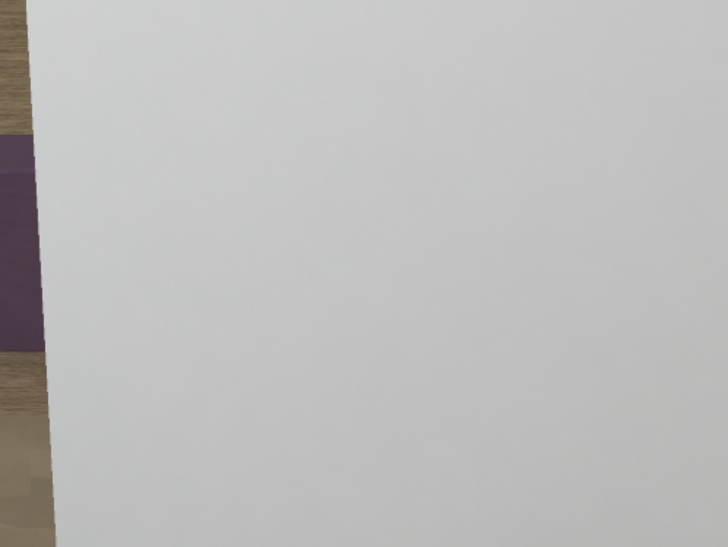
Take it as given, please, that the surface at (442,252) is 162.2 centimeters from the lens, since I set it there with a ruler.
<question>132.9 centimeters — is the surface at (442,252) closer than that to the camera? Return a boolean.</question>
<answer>False</answer>
